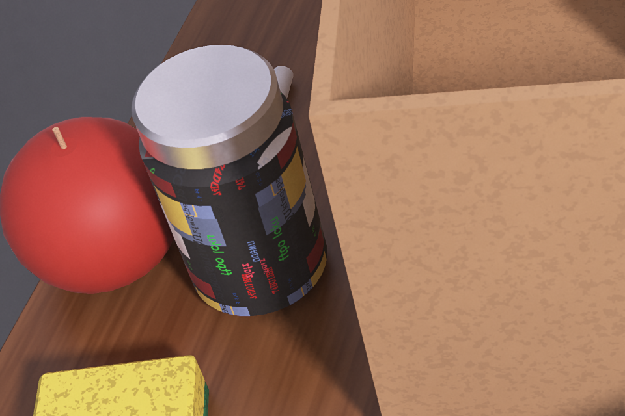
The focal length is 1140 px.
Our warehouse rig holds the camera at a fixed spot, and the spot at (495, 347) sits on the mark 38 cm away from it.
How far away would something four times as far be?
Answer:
152 cm
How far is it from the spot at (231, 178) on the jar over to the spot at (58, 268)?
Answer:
9.7 cm
